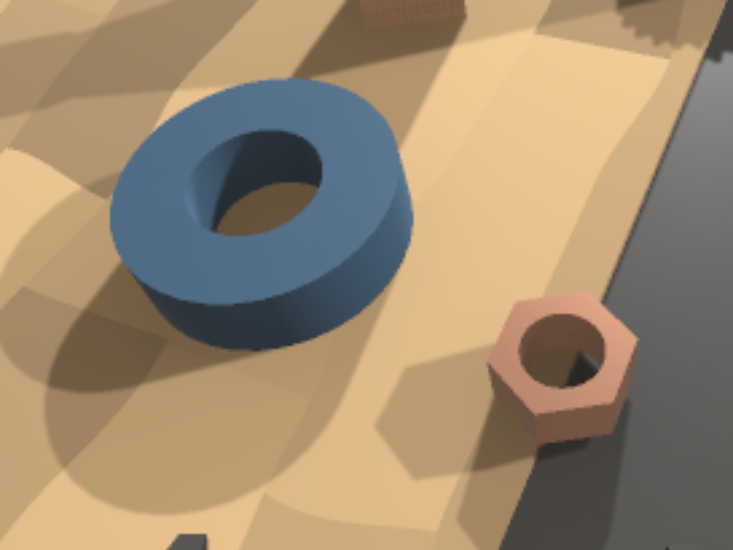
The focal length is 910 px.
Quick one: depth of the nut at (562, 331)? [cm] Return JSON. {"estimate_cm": 18.4}
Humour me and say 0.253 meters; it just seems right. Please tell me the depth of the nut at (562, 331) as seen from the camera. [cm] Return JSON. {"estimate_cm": 18.4}
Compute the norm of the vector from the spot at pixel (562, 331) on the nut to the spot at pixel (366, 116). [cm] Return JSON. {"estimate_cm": 7}
